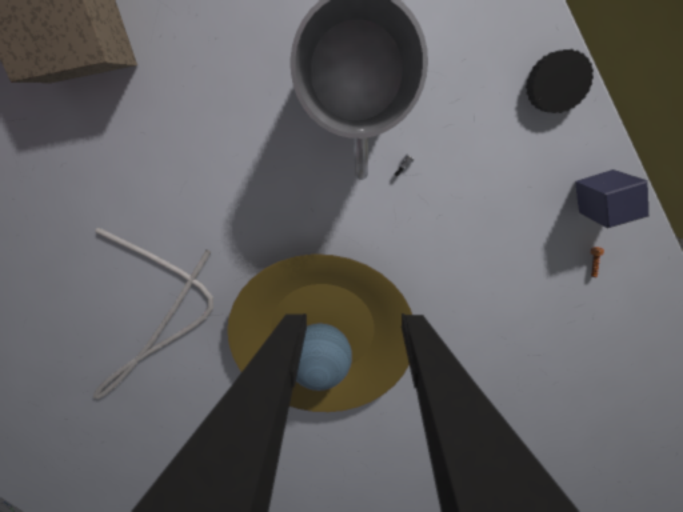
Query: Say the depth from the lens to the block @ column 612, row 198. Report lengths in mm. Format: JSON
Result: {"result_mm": 327}
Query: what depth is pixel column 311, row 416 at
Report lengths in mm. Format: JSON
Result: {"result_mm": 492}
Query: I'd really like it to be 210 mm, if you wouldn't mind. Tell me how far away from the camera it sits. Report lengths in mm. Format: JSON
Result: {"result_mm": 492}
